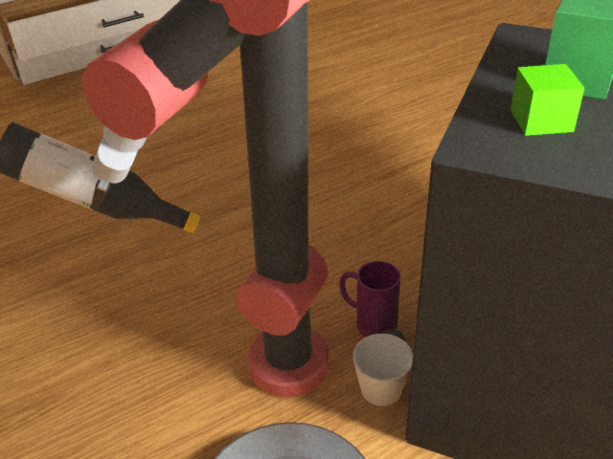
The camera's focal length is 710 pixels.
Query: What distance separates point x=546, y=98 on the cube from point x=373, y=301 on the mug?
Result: 0.489m
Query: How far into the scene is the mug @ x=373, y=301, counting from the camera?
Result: 1.109m
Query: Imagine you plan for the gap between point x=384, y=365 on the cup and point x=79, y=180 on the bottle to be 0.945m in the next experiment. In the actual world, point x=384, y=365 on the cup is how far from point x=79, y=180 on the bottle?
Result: 0.534m
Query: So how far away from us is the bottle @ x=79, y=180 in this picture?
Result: 1.019m
